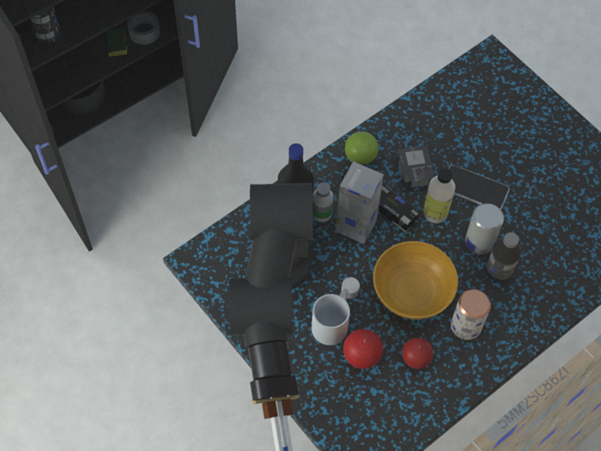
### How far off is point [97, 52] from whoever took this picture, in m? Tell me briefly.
The camera depth at point [97, 52] is 3.41 m.

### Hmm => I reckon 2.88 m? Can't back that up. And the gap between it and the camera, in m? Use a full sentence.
Seen from the camera, point [97, 52] lies at a depth of 3.41 m.

